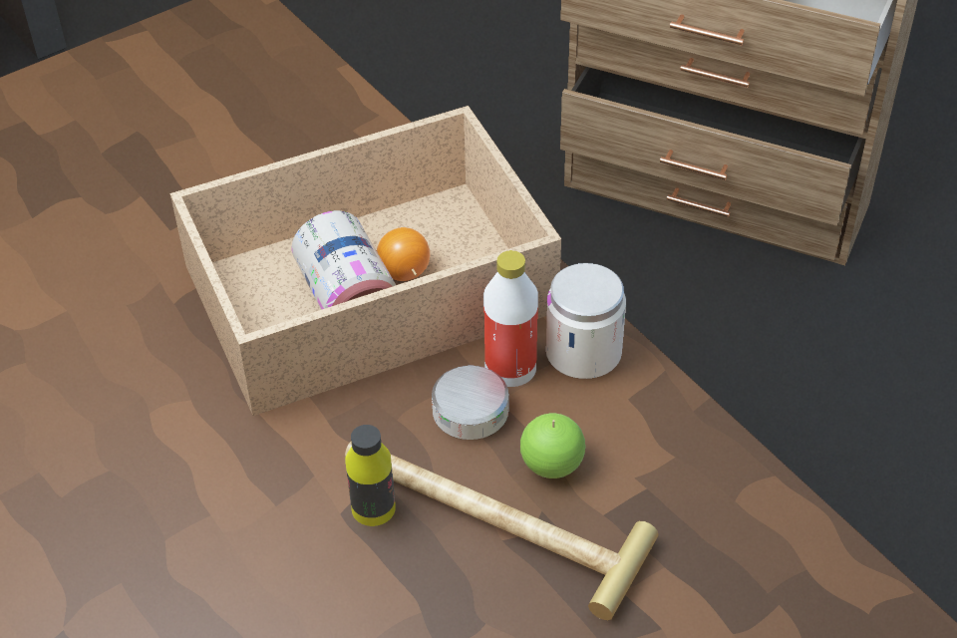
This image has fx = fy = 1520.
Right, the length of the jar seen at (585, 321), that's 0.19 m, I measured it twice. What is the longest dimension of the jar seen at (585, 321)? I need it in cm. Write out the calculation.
Real span ~ 19.0 cm (your figure)
So the length is 19.0 cm.
